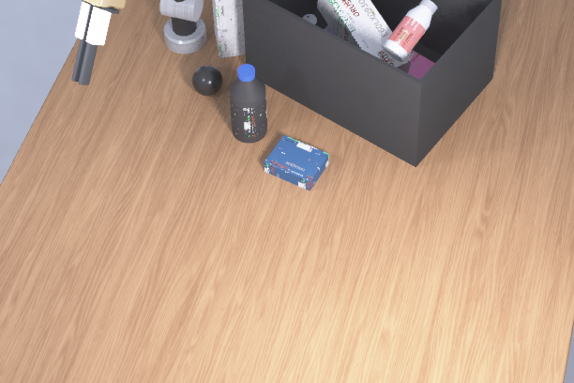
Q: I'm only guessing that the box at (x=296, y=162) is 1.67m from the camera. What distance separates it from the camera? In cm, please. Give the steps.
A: Physical size ≈ 9.6 cm
Edges: (272, 152), (321, 173)
Size in pixels = √((321 - 272)² + (173 - 152)²) = 53 px
Focal length ≈ 1500 px
Depth = focal length × physical size / size in pixels = 1500 × 9.6 / 53 = 271.7 cm
